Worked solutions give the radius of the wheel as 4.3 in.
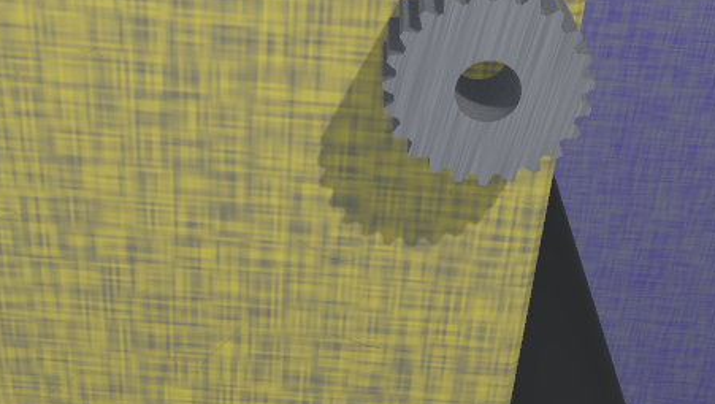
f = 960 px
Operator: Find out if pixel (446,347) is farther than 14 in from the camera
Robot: no
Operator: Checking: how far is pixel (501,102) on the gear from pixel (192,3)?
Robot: about 3 in
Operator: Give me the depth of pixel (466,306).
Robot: about 10 in
